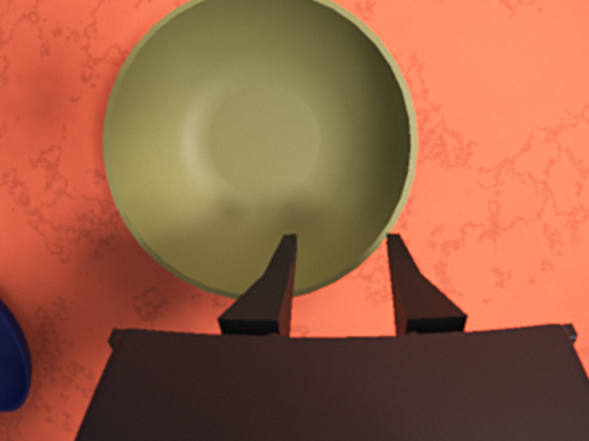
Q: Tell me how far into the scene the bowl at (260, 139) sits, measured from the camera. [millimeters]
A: 216
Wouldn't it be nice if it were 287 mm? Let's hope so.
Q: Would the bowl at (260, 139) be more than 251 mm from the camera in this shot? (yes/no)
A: No.
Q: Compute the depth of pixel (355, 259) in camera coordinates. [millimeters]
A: 189
